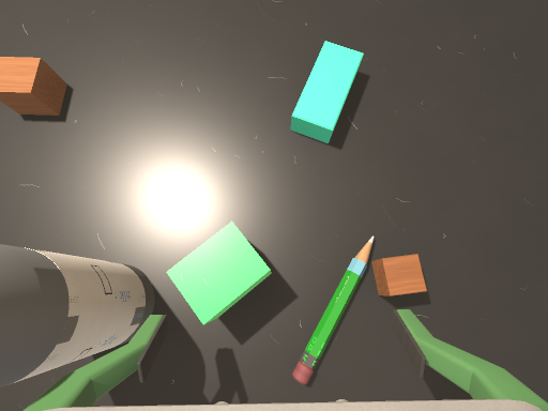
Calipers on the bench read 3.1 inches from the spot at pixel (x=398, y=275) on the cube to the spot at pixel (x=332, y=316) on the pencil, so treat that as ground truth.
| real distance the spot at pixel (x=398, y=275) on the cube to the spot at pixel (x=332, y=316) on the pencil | 3.1 inches. |
